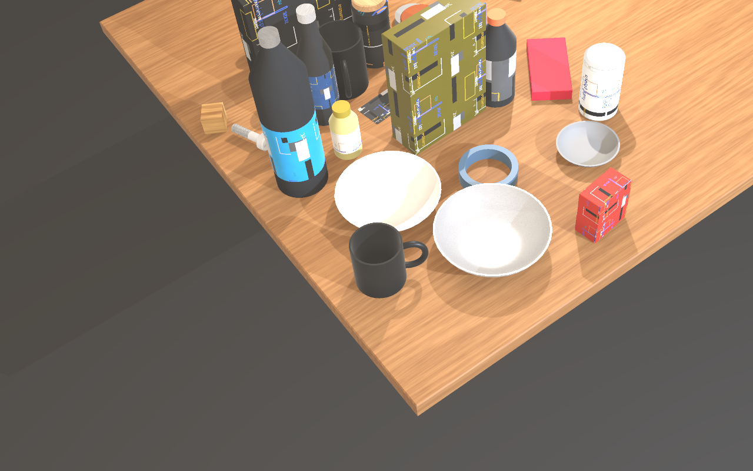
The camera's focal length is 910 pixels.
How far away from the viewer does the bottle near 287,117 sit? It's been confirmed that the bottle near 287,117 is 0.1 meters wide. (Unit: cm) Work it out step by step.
Actual size = 10.0 cm (given)
Edges: (258, 118), (313, 104)
Size in the image = √((313 − 258)² + (118 − 104)²) = 57 px
Distance from the camera = focal length × actual size / size in the image = 910 × 10.0 / 57 = 159.6 cm
